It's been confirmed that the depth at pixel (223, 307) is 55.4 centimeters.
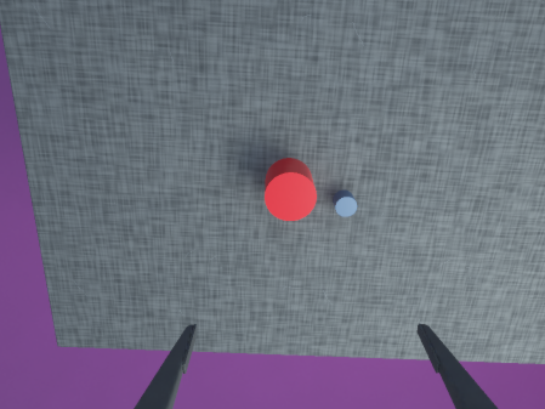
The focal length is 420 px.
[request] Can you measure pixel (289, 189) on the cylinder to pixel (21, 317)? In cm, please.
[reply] 144.1 centimeters
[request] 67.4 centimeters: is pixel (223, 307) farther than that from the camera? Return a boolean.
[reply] false
